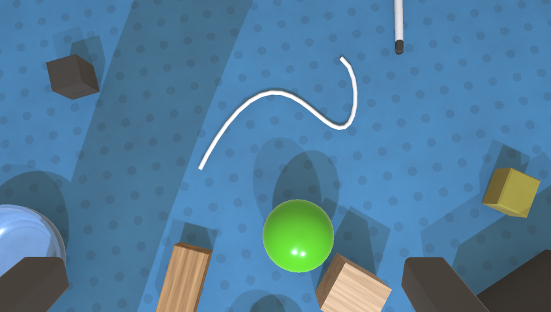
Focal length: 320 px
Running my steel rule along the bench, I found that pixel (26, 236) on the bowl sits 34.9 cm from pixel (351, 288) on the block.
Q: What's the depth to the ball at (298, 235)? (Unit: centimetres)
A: roughly 28.2 cm
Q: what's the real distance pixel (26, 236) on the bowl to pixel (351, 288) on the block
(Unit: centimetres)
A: 34.9 cm
